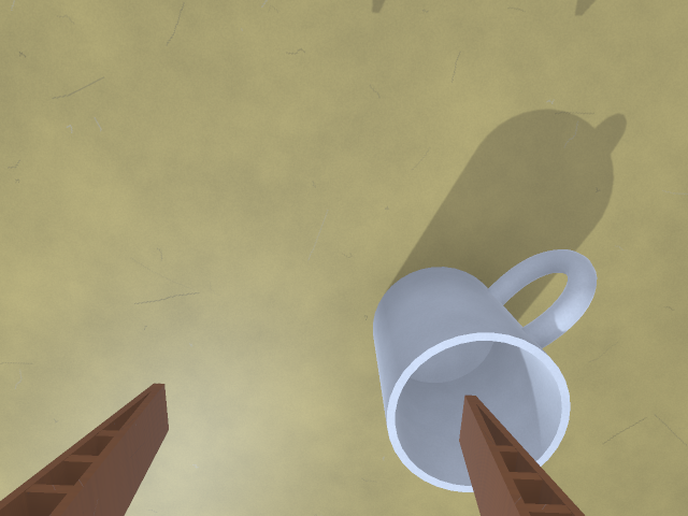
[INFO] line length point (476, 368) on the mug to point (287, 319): 10.1 cm
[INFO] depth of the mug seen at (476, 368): 24.4 cm
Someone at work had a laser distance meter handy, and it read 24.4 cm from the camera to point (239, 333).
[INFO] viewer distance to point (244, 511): 27.5 cm
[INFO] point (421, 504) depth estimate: 27.4 cm
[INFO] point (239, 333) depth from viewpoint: 24.4 cm
